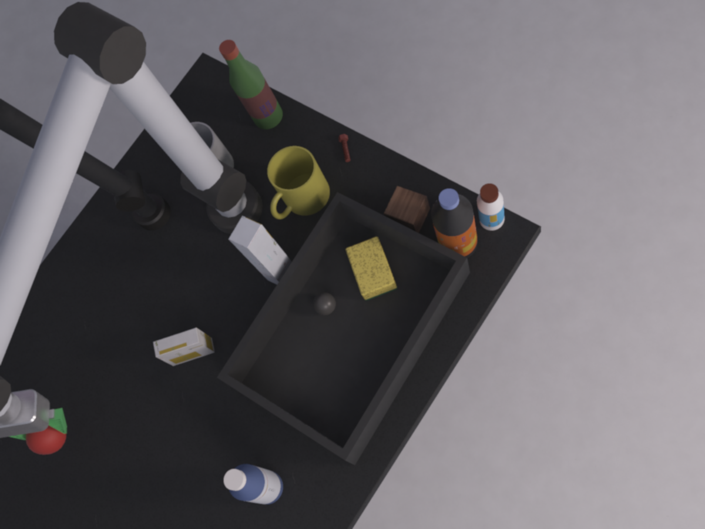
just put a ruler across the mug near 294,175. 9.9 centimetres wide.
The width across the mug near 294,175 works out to 9.9 centimetres.
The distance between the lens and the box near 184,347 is 134.2 centimetres.
